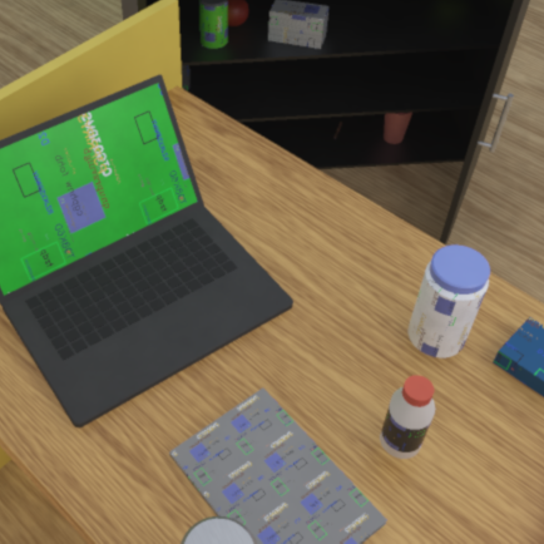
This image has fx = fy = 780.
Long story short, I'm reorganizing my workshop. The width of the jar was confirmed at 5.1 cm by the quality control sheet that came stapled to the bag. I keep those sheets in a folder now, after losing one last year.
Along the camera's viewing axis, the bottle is 61.3 cm out.
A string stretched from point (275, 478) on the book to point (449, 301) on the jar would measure 20.8 cm.
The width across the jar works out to 5.1 cm.
